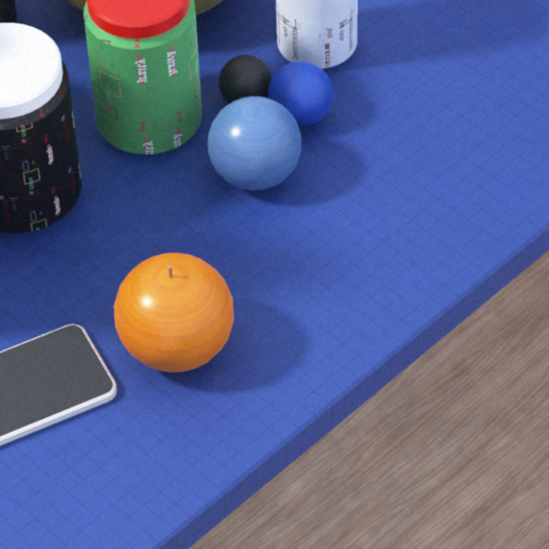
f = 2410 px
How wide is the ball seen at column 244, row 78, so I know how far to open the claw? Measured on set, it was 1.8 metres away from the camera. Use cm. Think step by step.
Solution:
Distance from the camera ≈ 180.0 cm (from the question)
Opposite edges: (219, 81), (271, 73)
Size in pixels = sqrt((271 - 219)^2 + (81 - 73)^2) = 53 px
True size = distance from the camera * size in pixels / focal length = 180.0 * 53 / 2410 = 4.0 cm
